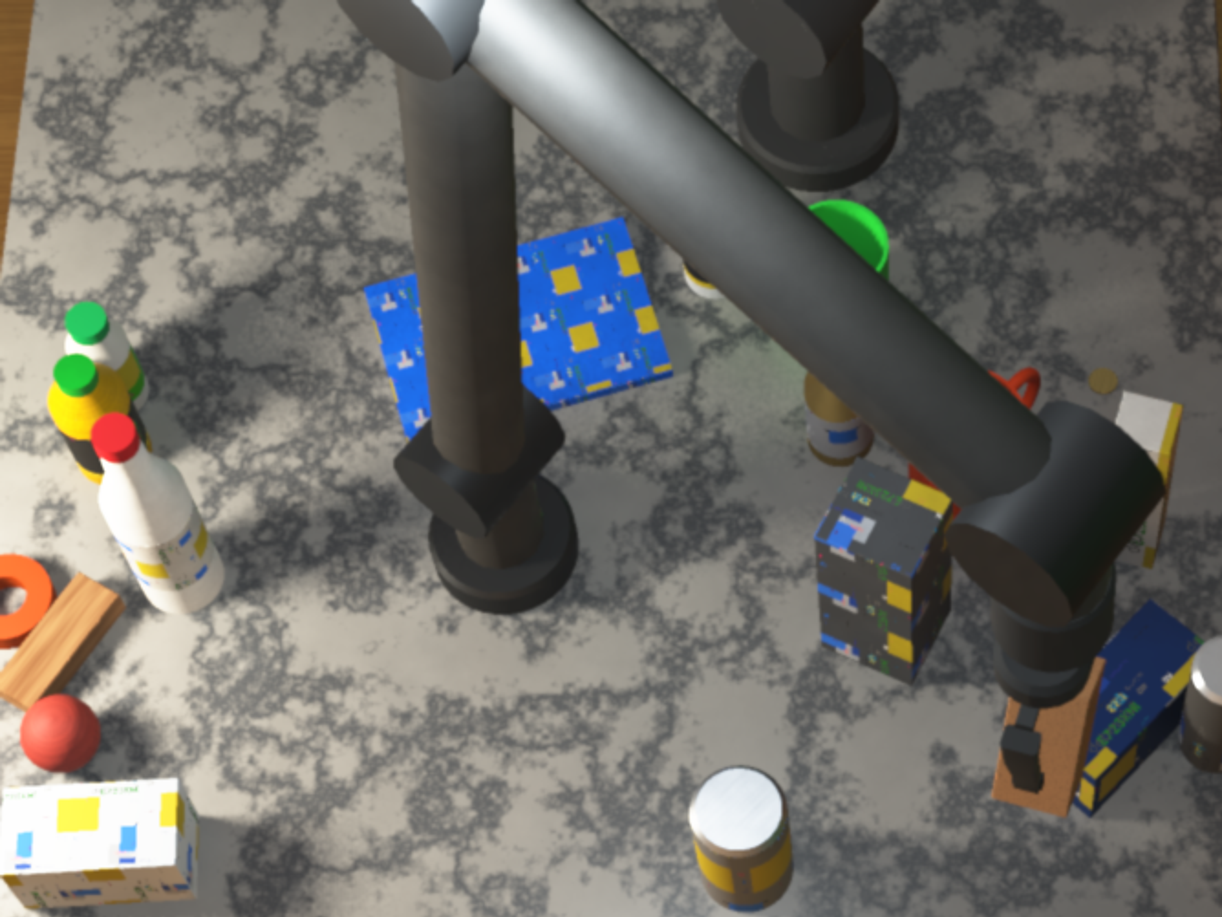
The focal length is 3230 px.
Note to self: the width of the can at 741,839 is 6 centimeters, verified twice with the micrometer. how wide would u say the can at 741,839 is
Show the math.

Actual size: about 6.0 cm (from the question)
There's nothing to calculate: the width is 6.0 cm.
